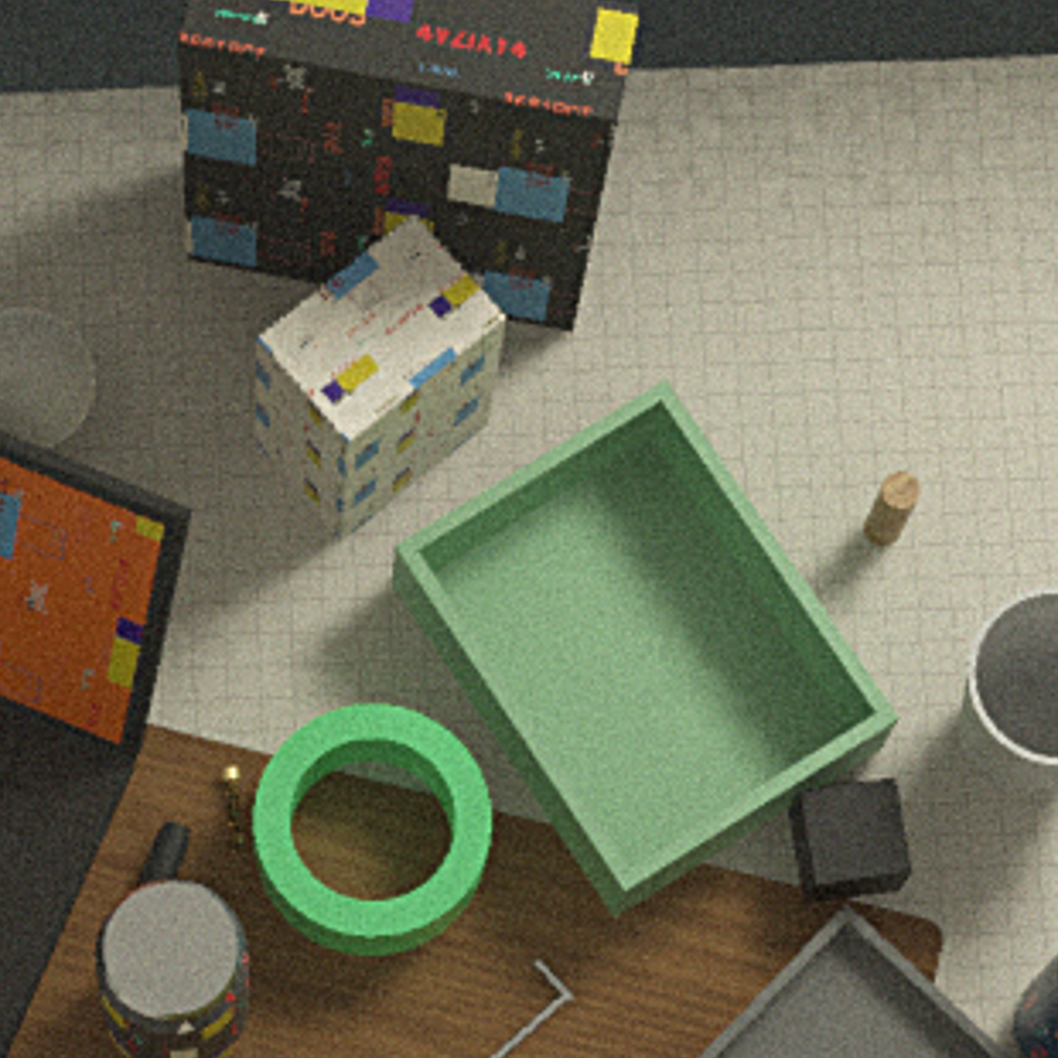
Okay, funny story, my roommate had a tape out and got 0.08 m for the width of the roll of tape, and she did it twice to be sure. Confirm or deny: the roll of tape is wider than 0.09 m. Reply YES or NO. NO.
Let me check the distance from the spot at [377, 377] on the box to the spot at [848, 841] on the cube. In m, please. Around 0.23 m.
